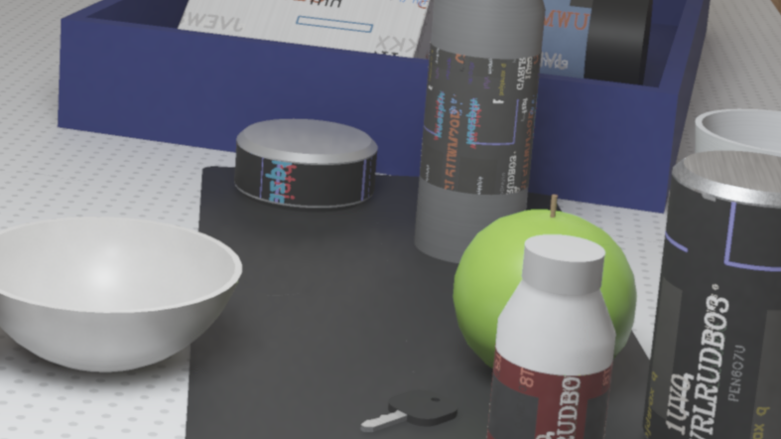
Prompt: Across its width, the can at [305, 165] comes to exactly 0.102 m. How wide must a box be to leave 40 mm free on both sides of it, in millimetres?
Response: 182 mm

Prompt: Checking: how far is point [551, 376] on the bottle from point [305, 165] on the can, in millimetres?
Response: 449 mm

